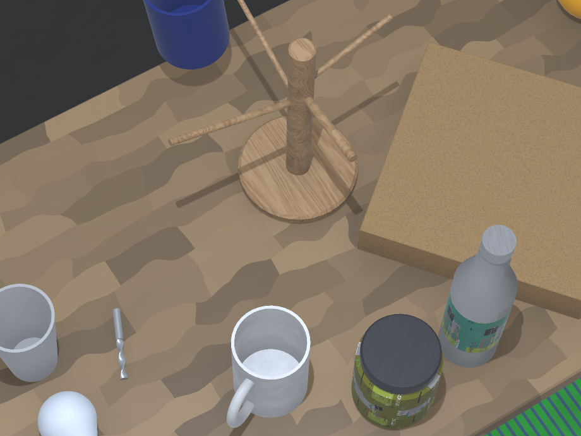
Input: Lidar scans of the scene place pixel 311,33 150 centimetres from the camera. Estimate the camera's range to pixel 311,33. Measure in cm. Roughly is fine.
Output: 150 centimetres
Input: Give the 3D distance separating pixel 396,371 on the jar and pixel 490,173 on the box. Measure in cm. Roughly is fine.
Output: 24 centimetres
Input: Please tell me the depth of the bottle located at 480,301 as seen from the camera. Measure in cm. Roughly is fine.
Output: 122 centimetres
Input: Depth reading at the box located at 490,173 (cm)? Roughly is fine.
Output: 138 centimetres
